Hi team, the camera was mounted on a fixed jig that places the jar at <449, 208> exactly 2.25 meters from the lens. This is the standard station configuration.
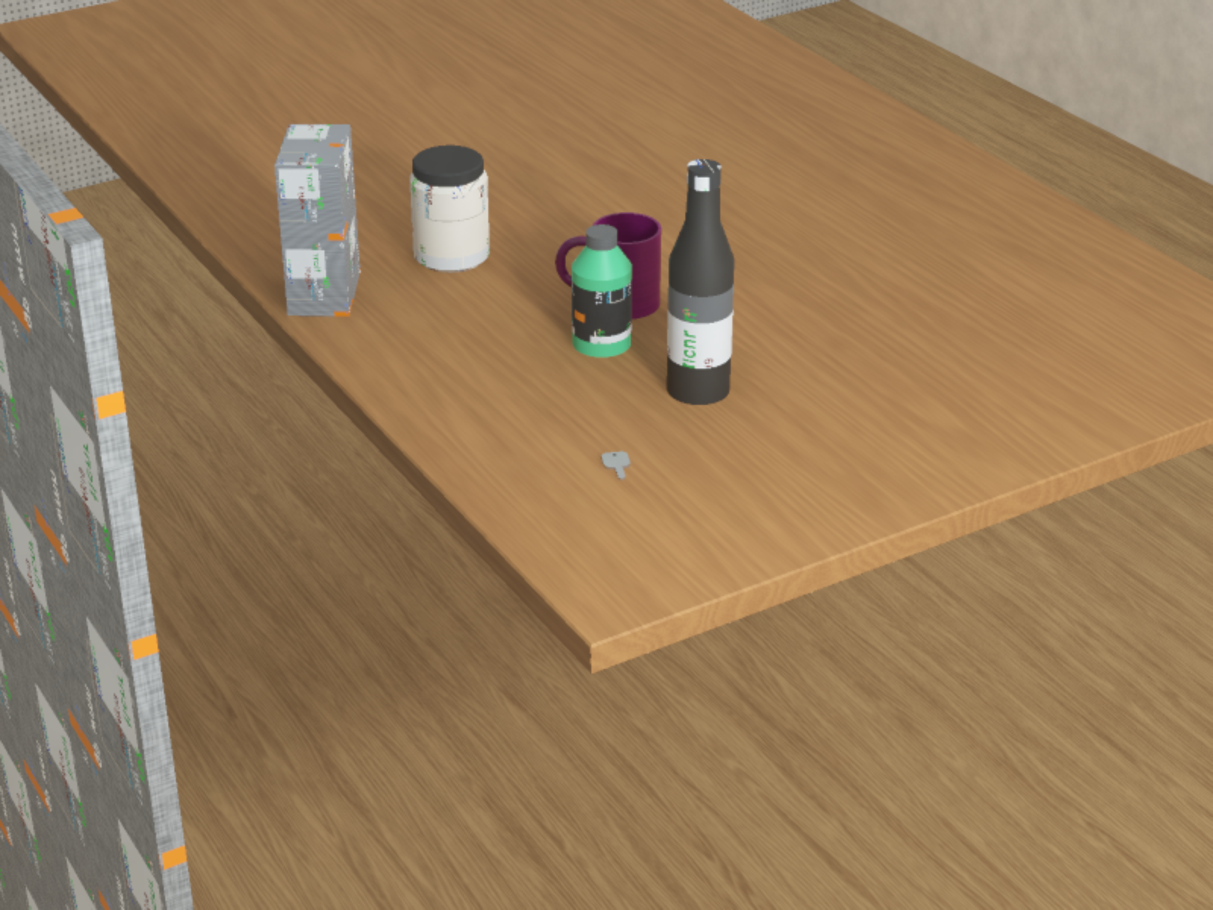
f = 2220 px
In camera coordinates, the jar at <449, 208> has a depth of 2.25 meters.
